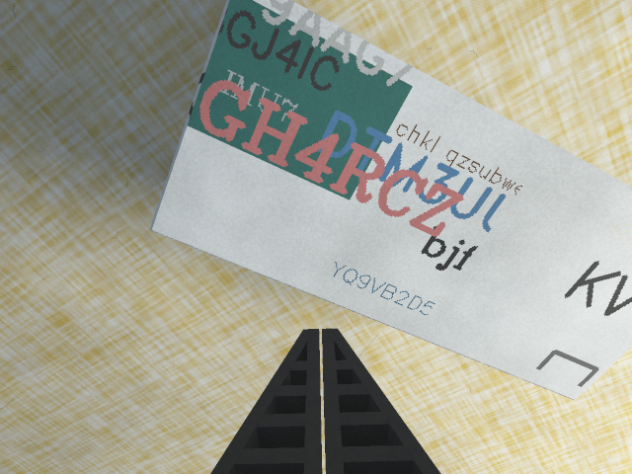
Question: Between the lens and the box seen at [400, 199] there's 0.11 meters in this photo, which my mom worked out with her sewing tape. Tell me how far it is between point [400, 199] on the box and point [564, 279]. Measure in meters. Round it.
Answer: 0.06

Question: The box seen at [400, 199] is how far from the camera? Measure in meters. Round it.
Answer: 0.11

